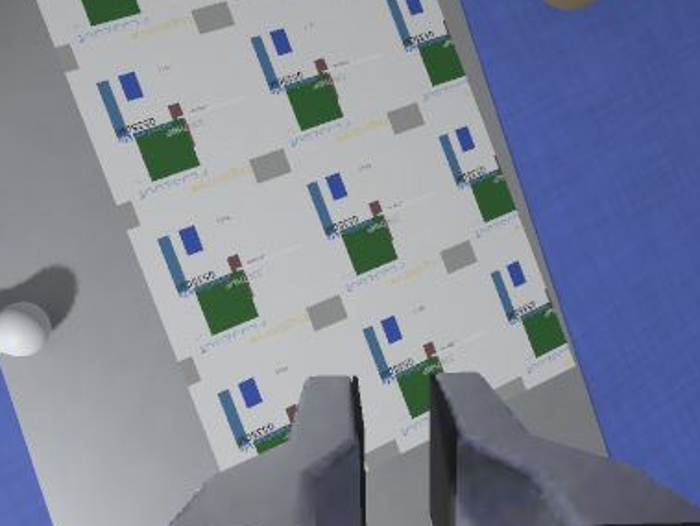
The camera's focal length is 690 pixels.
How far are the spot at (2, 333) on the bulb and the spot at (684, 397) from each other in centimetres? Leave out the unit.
38.9

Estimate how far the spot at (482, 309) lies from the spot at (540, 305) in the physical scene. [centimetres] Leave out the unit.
3.7

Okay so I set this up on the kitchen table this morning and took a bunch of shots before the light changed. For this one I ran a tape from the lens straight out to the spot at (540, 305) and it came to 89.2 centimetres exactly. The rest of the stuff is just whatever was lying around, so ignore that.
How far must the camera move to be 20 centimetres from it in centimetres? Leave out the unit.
69.2

